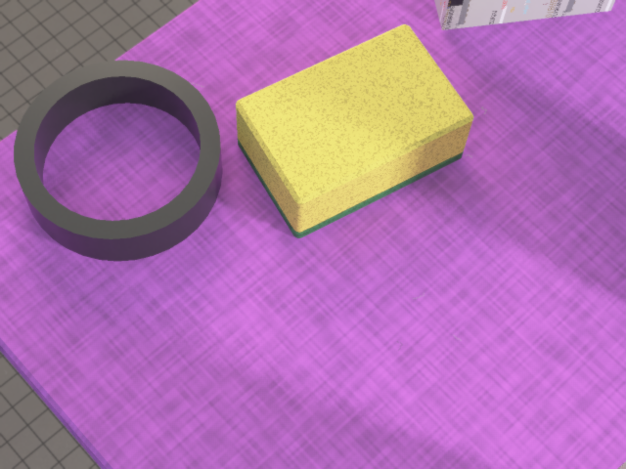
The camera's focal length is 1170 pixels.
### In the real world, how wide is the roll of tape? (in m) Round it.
Roughly 0.09 m.

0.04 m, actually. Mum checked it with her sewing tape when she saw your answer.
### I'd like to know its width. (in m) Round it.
0.04 m

